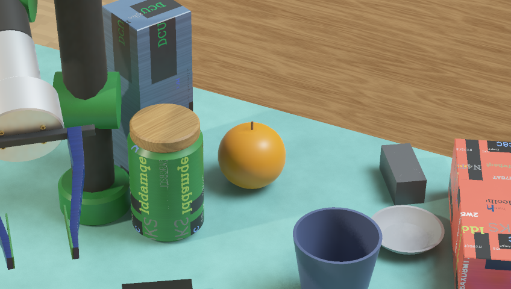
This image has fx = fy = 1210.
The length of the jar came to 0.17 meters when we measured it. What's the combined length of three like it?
0.51 meters
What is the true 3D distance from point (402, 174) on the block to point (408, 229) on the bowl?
approximately 0.08 meters
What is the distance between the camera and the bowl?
approximately 1.53 meters
